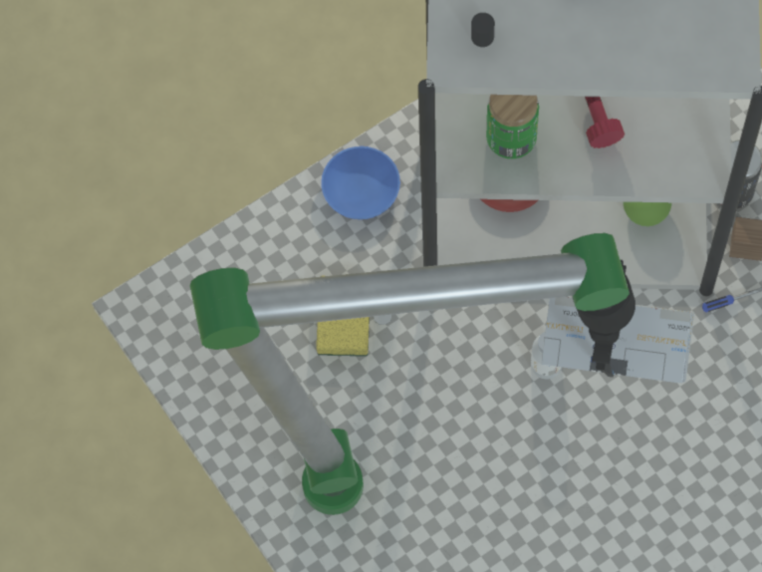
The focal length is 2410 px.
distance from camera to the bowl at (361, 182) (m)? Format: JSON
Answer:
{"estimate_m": 3.5}
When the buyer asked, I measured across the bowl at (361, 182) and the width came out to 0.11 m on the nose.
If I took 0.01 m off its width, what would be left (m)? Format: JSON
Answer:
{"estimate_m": 0.1}
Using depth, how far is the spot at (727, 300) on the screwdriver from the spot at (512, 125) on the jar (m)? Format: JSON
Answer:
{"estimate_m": 0.52}
